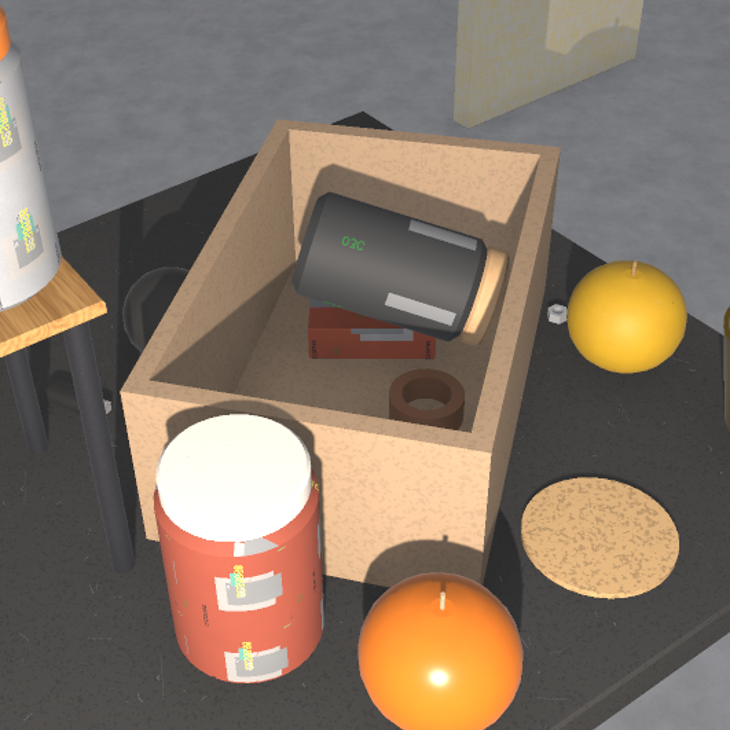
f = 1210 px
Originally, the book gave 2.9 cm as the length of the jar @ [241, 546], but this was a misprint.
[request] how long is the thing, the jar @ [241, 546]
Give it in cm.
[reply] Around 14.2 cm
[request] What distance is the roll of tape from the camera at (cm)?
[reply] Around 80.4 cm
